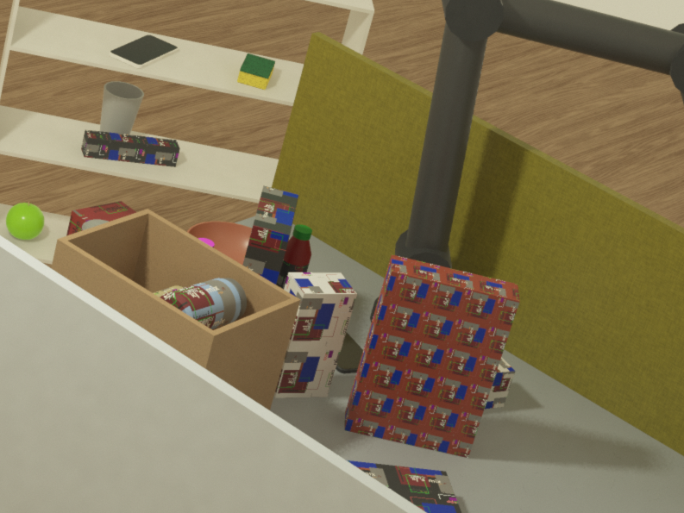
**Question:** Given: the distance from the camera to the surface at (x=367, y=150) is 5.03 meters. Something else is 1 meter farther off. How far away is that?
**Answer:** 6.03 meters.

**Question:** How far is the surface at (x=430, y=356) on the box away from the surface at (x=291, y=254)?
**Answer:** Roughly 0.55 meters.

